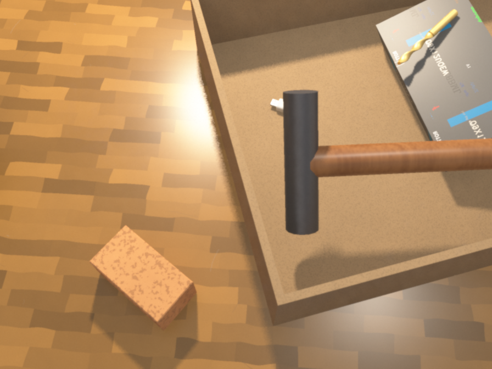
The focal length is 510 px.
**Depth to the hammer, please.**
approx. 38.9 centimetres

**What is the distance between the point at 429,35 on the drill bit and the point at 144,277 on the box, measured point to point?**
approx. 33.2 centimetres

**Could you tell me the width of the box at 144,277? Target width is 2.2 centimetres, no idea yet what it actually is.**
approx. 4 centimetres

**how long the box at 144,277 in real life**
approx. 7.8 centimetres

